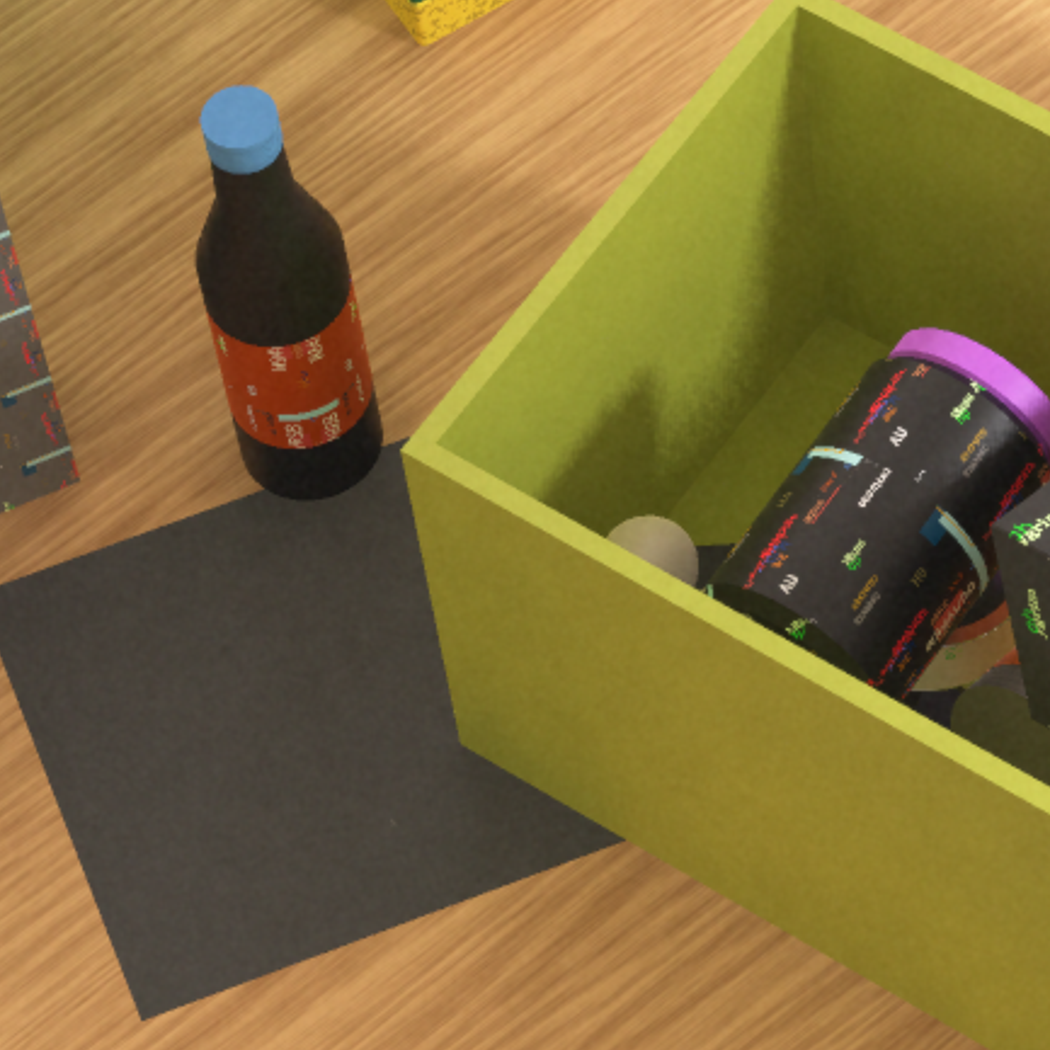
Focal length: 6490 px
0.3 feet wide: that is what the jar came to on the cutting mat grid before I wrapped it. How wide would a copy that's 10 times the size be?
It works out to 3 feet.

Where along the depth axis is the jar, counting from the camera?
The depth is 8.7 feet.

